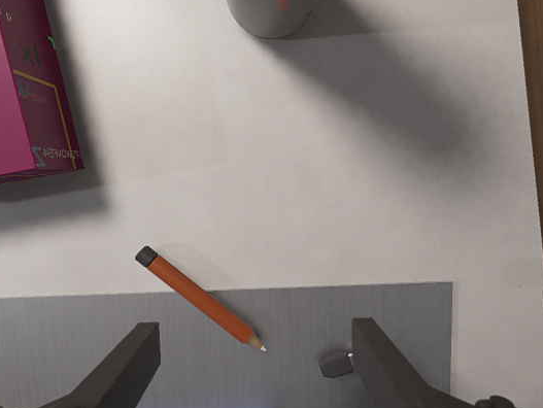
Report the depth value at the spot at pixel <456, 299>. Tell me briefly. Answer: The camera is 207 millimetres from the spot at pixel <456, 299>.
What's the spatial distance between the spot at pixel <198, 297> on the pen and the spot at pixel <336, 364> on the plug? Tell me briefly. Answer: Just about 96 millimetres.
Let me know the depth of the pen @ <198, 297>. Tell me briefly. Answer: Around 191 millimetres.
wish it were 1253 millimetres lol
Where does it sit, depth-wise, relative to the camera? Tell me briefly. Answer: Roughly 191 millimetres.
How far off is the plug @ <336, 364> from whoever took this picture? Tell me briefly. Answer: Estimated at 202 millimetres.
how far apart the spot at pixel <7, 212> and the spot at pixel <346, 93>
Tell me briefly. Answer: Looks like 221 millimetres.
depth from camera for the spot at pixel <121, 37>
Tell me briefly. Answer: Roughly 186 millimetres.
